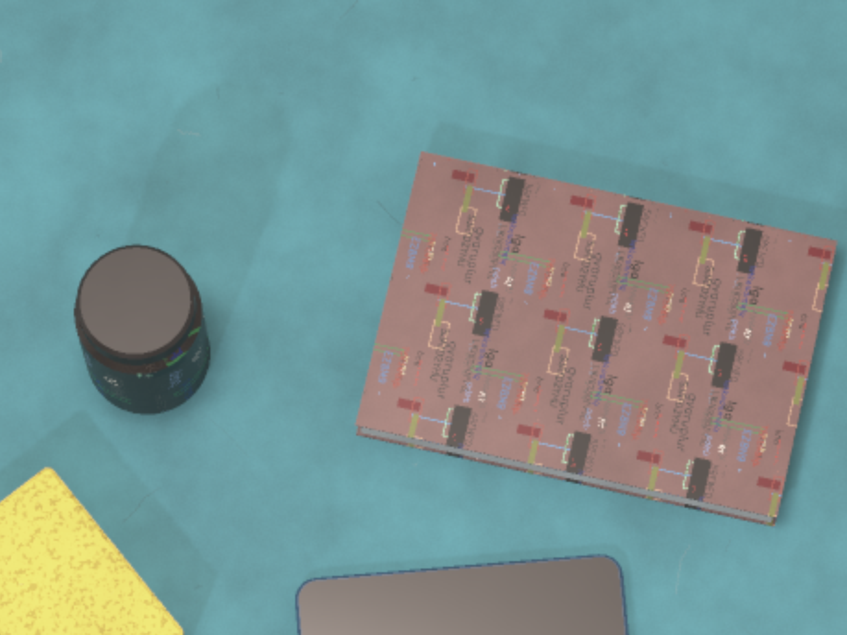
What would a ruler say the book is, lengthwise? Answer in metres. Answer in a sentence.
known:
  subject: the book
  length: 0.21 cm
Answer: It looks closer to 0.21 metres, so I'd double-check that 0.21 cm.
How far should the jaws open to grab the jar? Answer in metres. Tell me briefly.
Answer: Just about 0.06 metres.
